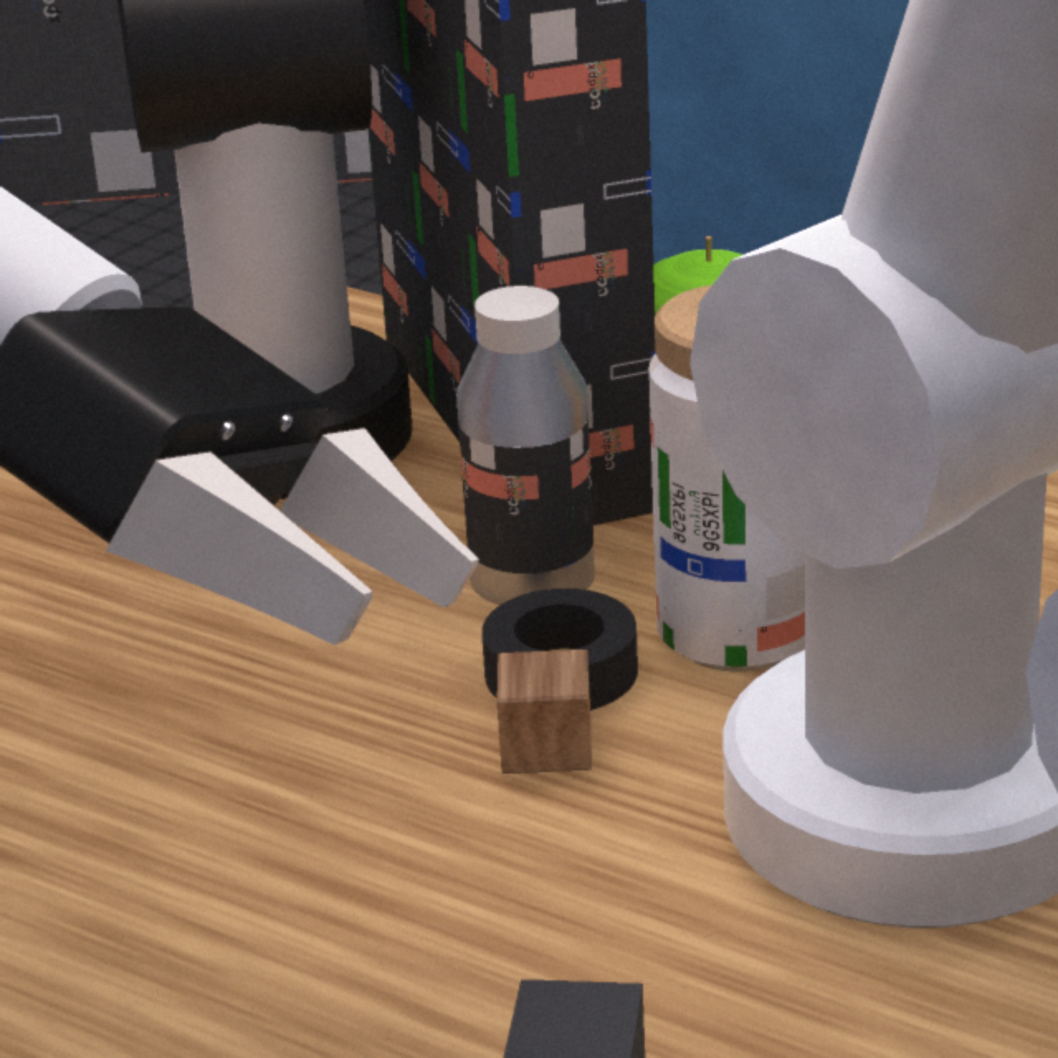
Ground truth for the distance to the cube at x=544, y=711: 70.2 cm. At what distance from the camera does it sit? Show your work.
Distance from the camera: about 70.2 cm (from the question)
There's nothing to calculate: the depth is 70.2 cm.
